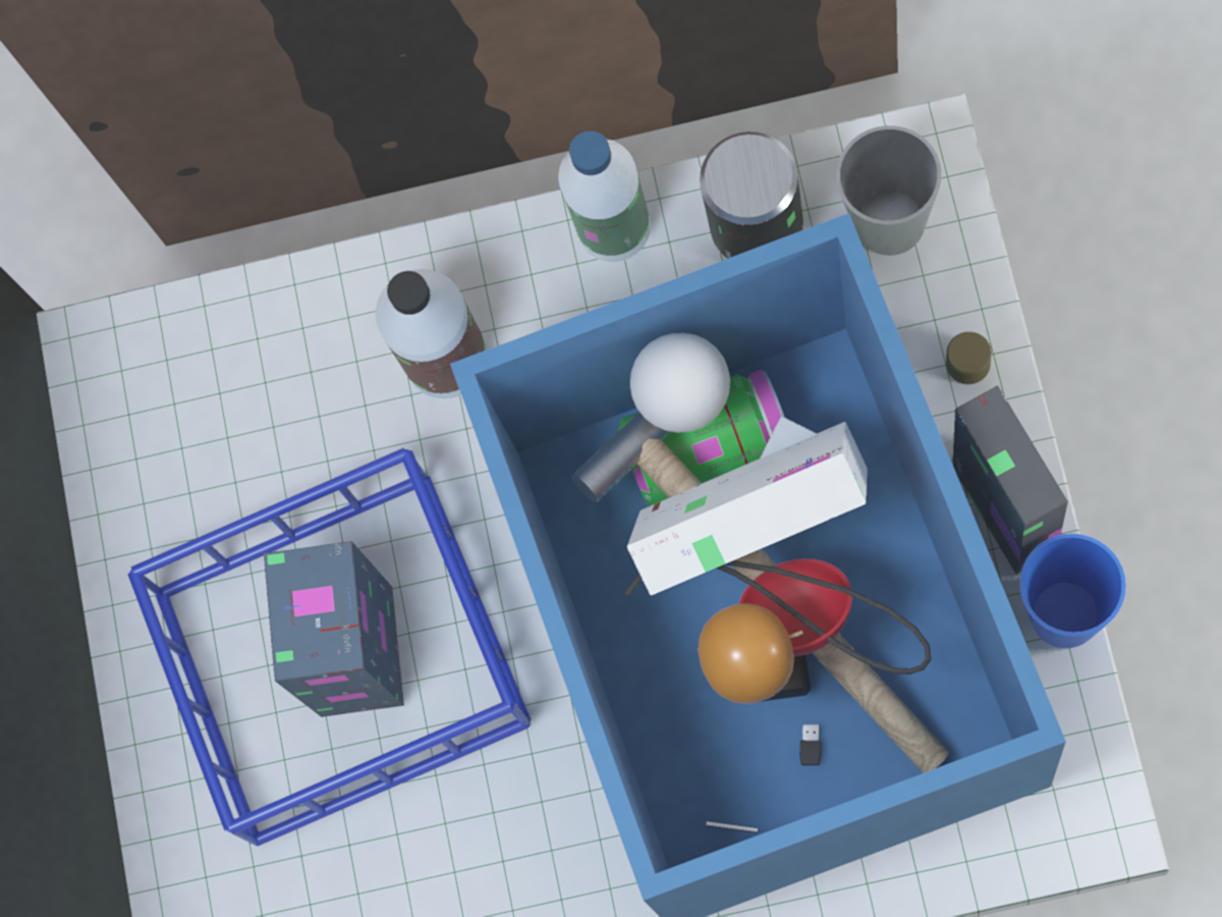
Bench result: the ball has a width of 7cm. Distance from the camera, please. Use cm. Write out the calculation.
Real size ≈ 7.0 cm (from the question)
Edge pixels: (630, 382), (729, 382)
Size in the image = 729 − 630 = 99 px
Focal length ≈ 2750 px
Depth = focal length × real size / size in the image = 2750 × 7.0 / 99 = 194.4 cm
